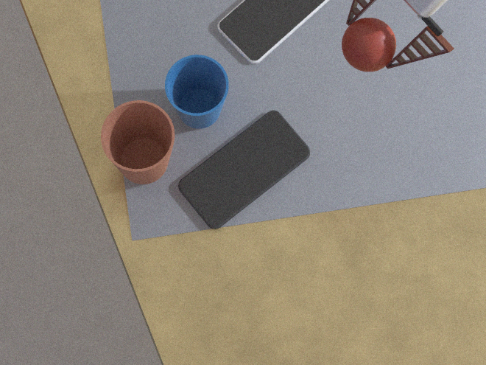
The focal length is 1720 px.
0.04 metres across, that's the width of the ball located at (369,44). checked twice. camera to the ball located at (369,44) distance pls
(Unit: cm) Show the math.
Physical span ≈ 4.0 cm (given)
Opposite edges: (342, 44), (395, 44)
Span in the image = 395 - 342 = 53 px
Distance from the camera = focal length · physical span / span in the image = 1720 · 4.0 / 53 = 129.8 cm
